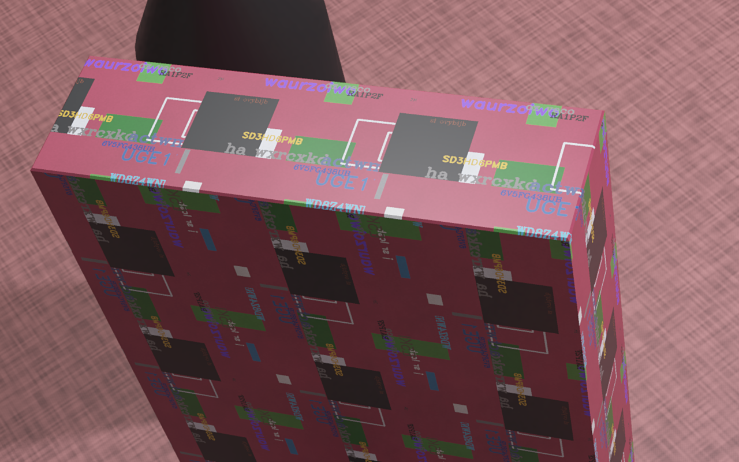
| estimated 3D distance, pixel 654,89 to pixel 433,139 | 43.7 cm. |
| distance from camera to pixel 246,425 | 71.6 cm. |
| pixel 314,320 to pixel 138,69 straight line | 11.6 cm. |
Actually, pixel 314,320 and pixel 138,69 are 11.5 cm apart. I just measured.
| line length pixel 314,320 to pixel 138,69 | 11.5 cm. |
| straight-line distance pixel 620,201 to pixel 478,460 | 29.5 cm. |
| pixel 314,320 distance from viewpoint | 62.5 cm. |
